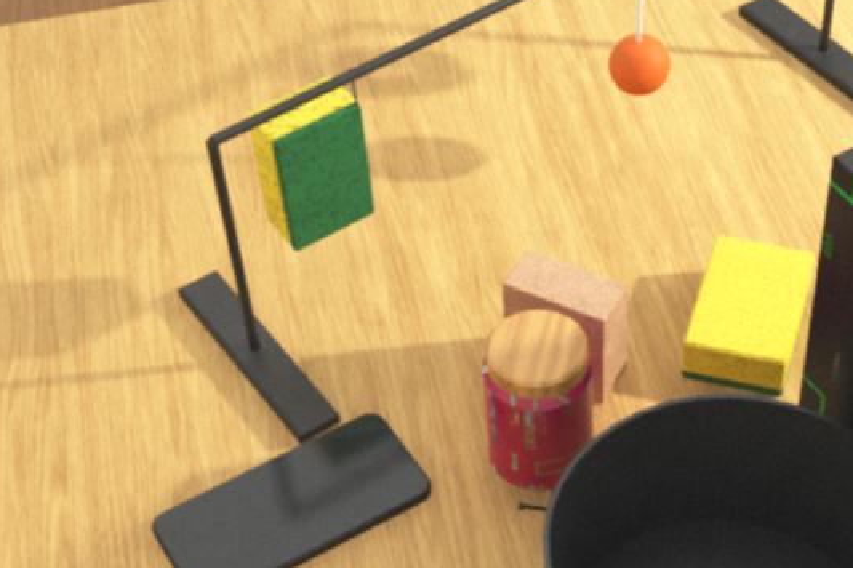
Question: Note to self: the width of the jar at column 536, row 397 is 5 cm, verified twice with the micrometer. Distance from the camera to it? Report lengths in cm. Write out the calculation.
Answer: Actual size: about 5.0 cm (given)
Edges: (485, 400), (591, 400)
Size in the image = 591 - 485 = 106 px
Focal length: about 1770 px
Depth = focal length * actual size / size in the image = 1770 * 5.0 / 106 = 83.5 cm
